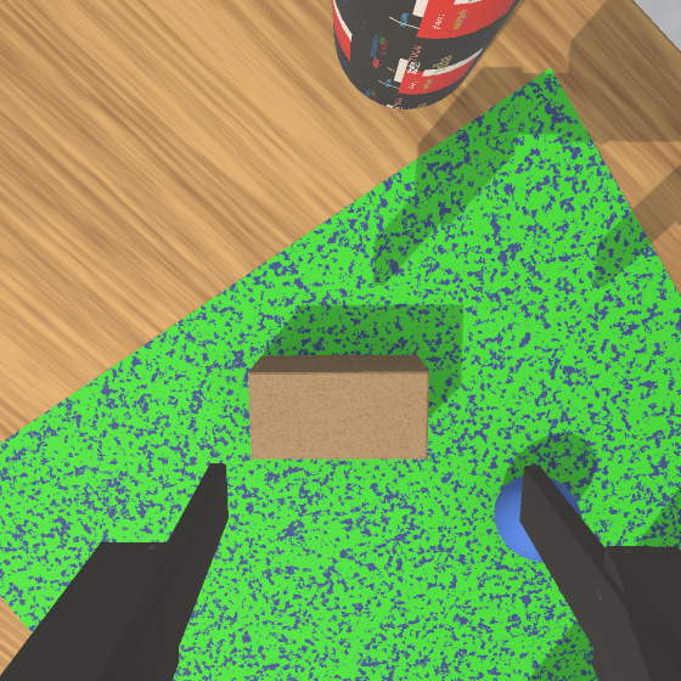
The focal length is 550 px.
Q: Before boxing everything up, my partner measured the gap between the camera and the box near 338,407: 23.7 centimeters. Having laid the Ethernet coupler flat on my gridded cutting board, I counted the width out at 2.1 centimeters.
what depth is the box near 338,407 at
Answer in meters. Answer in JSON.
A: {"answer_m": 0.237}
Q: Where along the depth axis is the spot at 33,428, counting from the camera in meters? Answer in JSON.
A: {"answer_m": 0.281}
